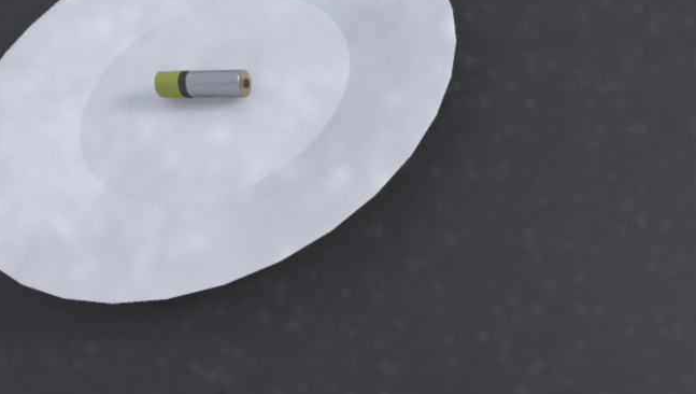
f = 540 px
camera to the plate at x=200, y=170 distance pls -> 27.2 cm.
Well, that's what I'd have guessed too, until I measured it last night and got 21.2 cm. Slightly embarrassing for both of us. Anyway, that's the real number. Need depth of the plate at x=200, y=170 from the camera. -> 21.2 cm.
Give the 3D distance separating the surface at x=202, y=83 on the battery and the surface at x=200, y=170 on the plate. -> 3.8 cm.
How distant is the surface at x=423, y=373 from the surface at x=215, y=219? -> 8.9 cm.
